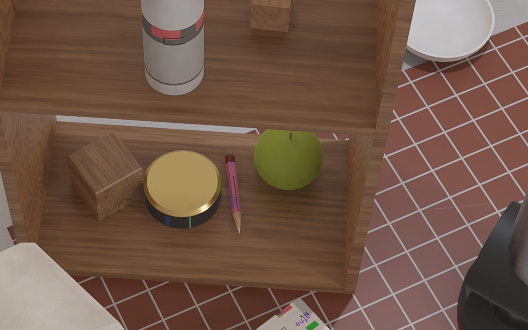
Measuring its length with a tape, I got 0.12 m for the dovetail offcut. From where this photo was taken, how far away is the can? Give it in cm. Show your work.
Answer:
Real span ~ 8.4 cm
Endpoints: (144, 192), (221, 187)
Apparent span = sqrt((221 - 144)**2 + (192 - 187)**2) = 77 px
Focal length ~ 1390 px
Distance from the camera = focal length * real span / apparent span = 1390 * 8.4 / 77 = 151.6 cm
